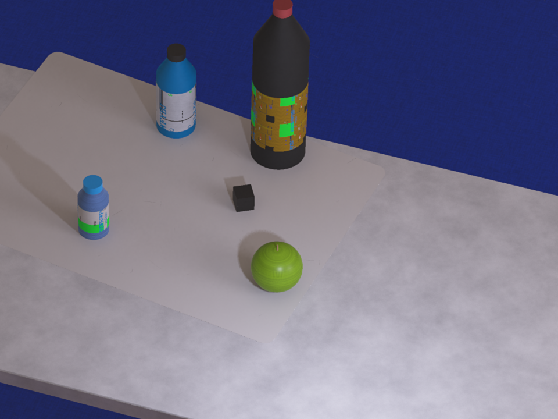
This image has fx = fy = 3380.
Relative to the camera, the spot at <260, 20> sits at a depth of 691 cm.
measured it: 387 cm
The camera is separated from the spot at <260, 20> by 387 cm.
